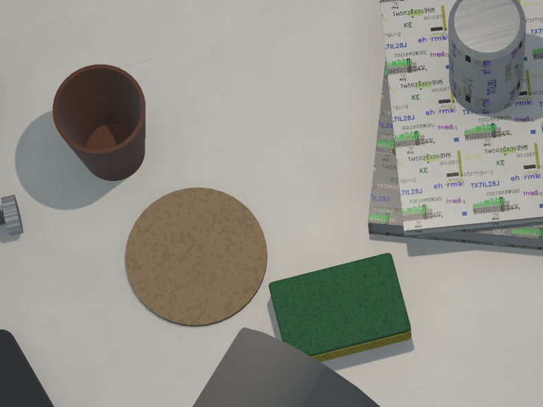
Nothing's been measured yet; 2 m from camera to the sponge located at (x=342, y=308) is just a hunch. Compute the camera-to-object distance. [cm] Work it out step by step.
Real span: about 6.4 cm
Edges: (329, 267), (351, 353)
Span in the image = sqrt((351 - 329)^2 + (353 - 267)^2) = 89 px
Focal length: about 3390 px
Distance from the camera = focal length * real span / span in the image = 3390 * 6.4 / 89 = 243.8 cm
